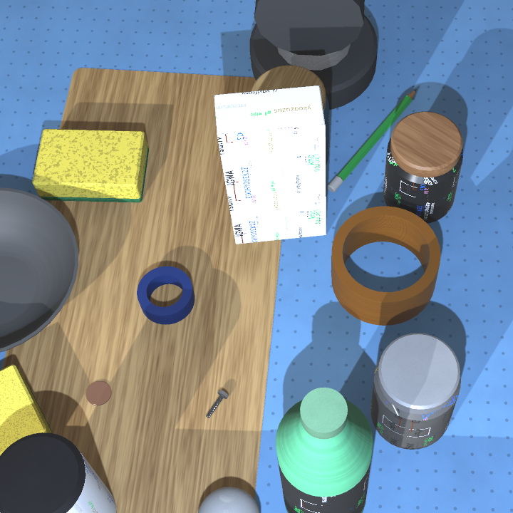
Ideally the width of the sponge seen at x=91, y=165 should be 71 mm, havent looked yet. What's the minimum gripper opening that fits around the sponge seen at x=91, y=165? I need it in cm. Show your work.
Depth ≈ 93.2 cm
Endpoints: (89, 201), (91, 130)
Span in pixels = sqrt((91 - 89)^2 + (201 - 130)^2) = 71 px
Focal length ≈ 990 px
Physical span = depth * span in pixels / focal length = 93.2 * 71 / 990 = 6.7 cm
